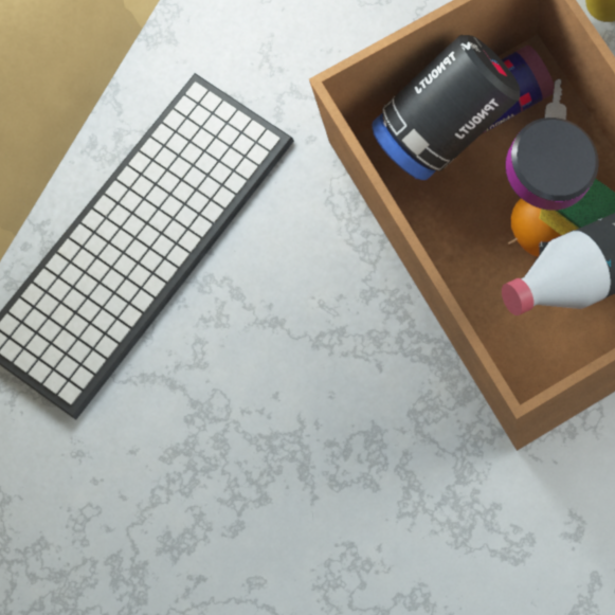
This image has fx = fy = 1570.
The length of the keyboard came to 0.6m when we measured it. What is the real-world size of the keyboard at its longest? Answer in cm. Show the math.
Real span ≈ 60.0 cm (your figure)
So the length is 60.0 cm.
